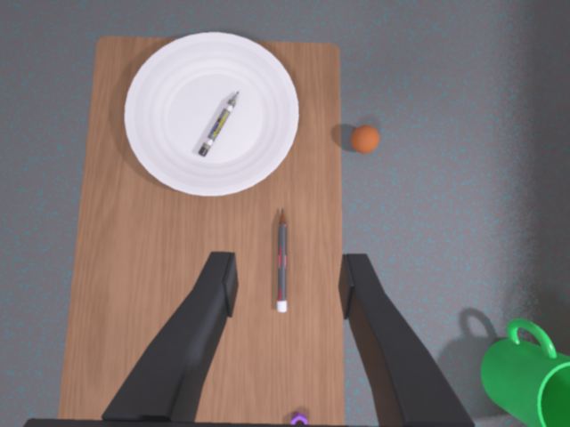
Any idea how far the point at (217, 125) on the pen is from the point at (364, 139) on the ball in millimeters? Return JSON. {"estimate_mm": 195}
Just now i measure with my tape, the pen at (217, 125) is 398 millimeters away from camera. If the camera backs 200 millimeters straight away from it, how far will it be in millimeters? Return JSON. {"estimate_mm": 598}
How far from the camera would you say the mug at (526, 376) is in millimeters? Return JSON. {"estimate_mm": 319}
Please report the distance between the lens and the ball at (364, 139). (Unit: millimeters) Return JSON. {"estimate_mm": 381}
